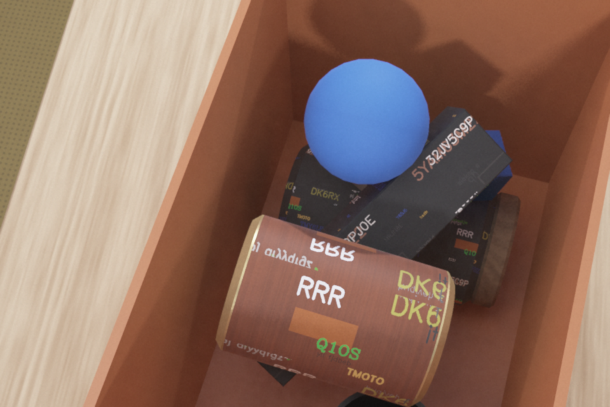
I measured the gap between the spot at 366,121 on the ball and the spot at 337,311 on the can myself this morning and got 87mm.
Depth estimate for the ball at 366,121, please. The camera sees the ball at 366,121 at a depth of 459mm.
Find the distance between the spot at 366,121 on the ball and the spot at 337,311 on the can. Measured in 3D, the distance from the spot at 366,121 on the ball to the spot at 337,311 on the can is 87mm.
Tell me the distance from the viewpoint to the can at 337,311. The range from the camera to the can at 337,311 is 447mm.
